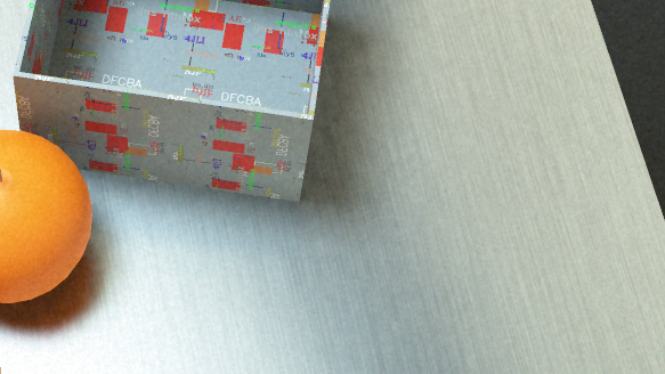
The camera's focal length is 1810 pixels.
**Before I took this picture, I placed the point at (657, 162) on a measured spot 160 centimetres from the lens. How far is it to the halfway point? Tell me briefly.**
That would be 80 centimetres.

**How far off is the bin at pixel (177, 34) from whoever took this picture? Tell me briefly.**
Depth: 84.4 centimetres.

